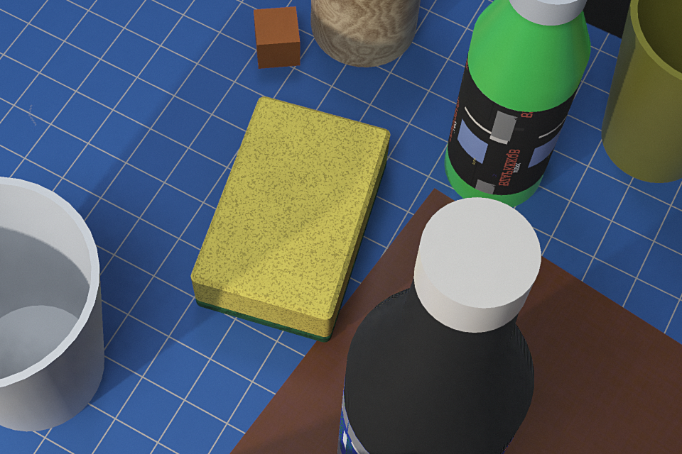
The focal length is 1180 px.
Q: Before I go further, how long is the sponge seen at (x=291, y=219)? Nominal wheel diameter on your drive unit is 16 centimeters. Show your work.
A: Distance from the camera ≈ 53.0 cm
Edges: (255, 322), (323, 112)
Size in pixels = sqrt((323 - 255)^2 + (322 - 112)^2) = 221 px
Physical size = distance from the camera * size in pixels / focal length = 53.0 * 221 / 1180 = 9.9 cm
